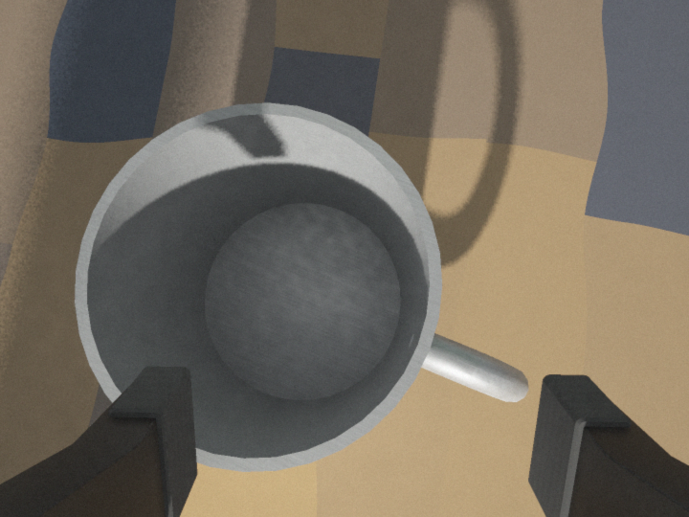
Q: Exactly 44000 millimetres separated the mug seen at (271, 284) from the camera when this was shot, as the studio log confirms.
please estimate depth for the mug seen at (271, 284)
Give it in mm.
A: I think there's been a mix-up: it looks like 212 millimetres, not 44000 millimetres.
